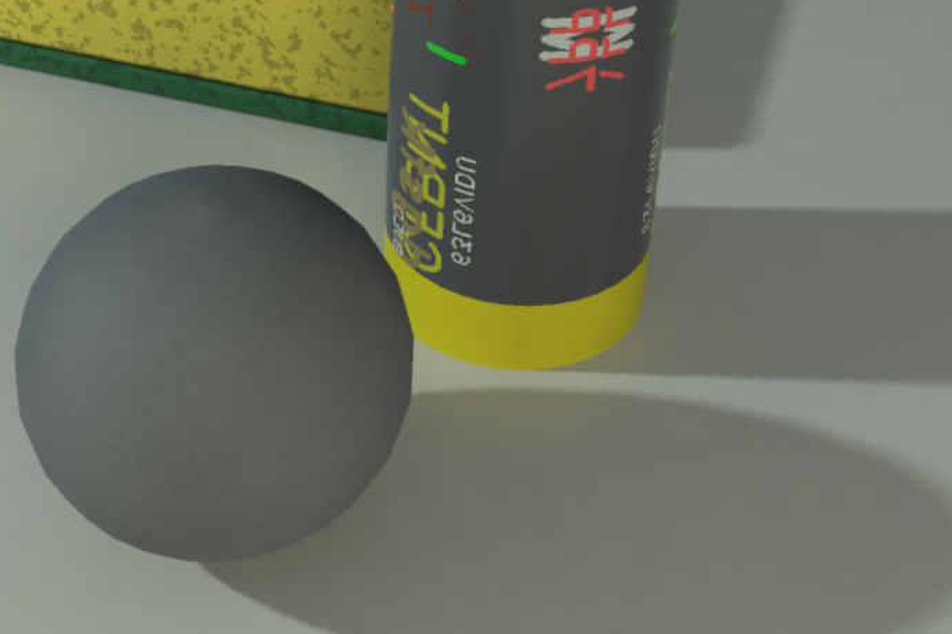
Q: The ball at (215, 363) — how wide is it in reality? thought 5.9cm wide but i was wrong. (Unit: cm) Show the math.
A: Depth ≈ 30.1 cm
Edges: (16, 363), (412, 363)
Apparent size = 412 - 16 = 396 px
Focal length ≈ 2020 px
Physical size = depth · apparent size / focal length = 30.1 · 396 / 2020 = 5.9 cm
